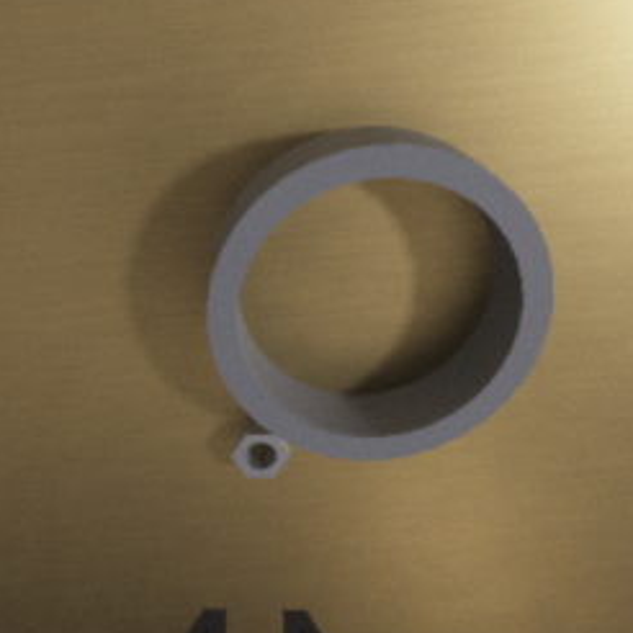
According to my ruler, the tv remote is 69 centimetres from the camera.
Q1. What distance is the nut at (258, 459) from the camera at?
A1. 23.7 centimetres

